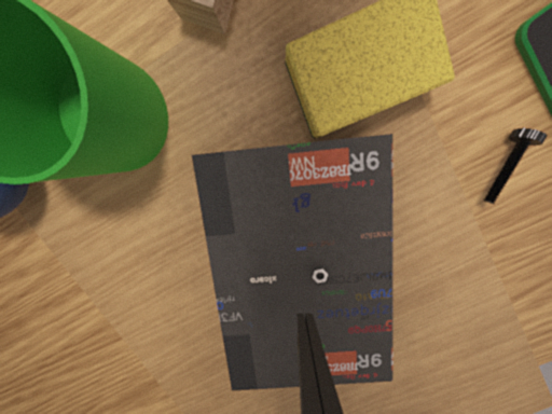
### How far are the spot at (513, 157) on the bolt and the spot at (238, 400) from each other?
I get 31.9 cm.

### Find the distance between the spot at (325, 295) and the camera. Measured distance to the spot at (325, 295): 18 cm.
The stated value is 18 cm.

